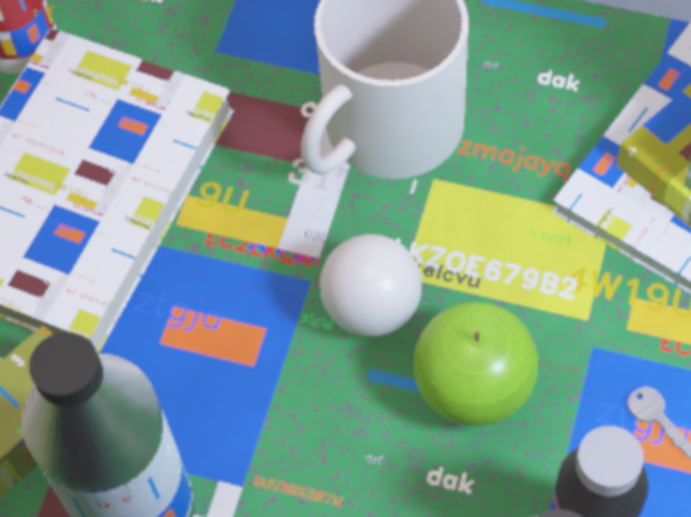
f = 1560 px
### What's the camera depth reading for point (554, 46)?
0.975 m

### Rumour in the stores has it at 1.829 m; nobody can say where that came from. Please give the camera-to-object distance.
0.975 m

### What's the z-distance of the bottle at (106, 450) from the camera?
0.704 m

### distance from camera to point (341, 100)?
0.864 m

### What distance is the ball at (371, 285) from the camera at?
0.841 m

